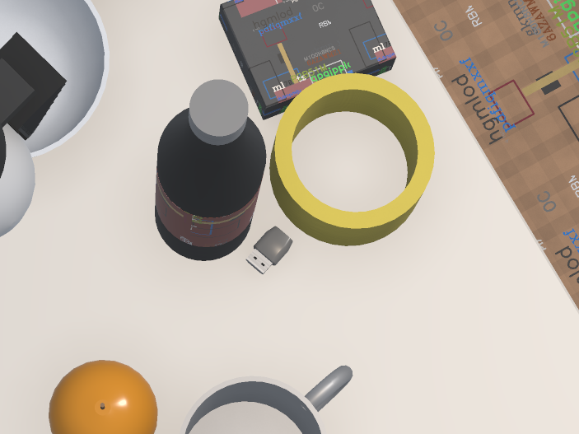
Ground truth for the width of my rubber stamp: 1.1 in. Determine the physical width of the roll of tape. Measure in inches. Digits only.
3.7
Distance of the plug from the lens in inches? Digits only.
49.7
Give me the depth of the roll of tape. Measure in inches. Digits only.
49.9
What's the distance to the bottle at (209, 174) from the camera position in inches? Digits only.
43.4
